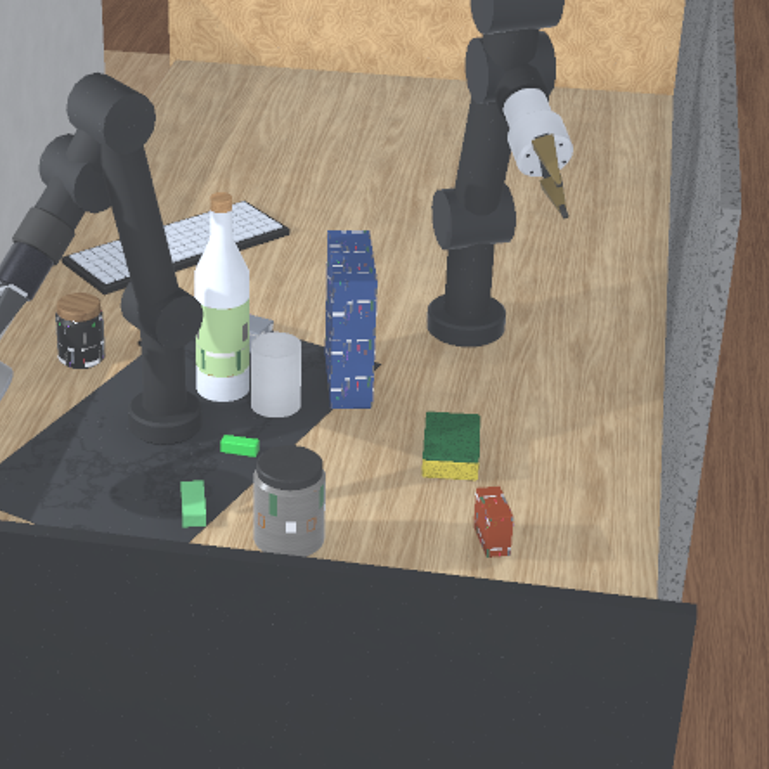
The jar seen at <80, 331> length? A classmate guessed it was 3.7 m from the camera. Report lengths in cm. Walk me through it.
Depth ≈ 271.2 cm
Edges: (78, 293), (82, 367)
Size in the image = √((82 − 78)² + (367 − 293)²) = 74 px
Focal length ≈ 1870 px
Actual size = depth × size in the image ÷ focal length = 271.2 × 74 ÷ 1870 = 10.7 cm
